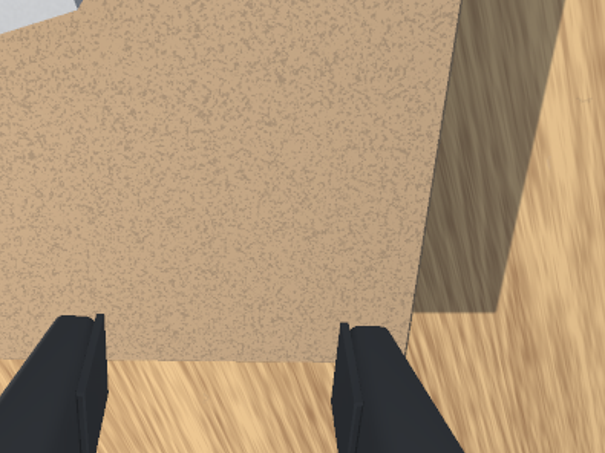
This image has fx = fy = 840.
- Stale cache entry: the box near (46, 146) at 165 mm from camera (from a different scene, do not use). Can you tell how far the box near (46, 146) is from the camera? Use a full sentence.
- Relative to the camera, the box near (46, 146) sits at a depth of 205 mm.
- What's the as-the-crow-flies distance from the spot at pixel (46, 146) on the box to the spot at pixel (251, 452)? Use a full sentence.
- The direct distance between the spot at pixel (46, 146) on the box and the spot at pixel (251, 452) works out to 143 mm.
